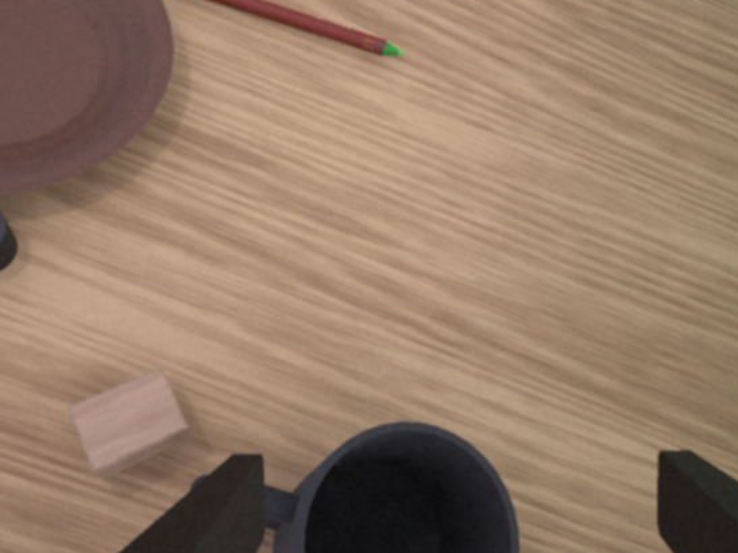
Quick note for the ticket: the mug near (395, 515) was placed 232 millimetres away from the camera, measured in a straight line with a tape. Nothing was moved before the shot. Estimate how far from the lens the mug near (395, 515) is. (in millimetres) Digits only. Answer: 232
